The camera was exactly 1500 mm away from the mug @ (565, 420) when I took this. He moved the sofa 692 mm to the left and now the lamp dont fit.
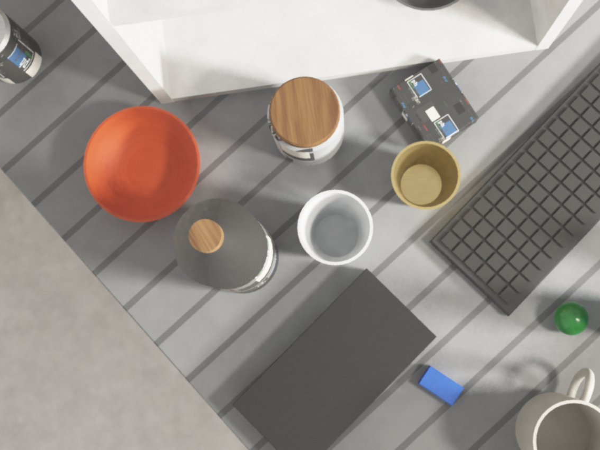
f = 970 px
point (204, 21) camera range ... 1578 mm
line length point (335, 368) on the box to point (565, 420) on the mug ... 369 mm
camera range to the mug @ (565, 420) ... 1500 mm
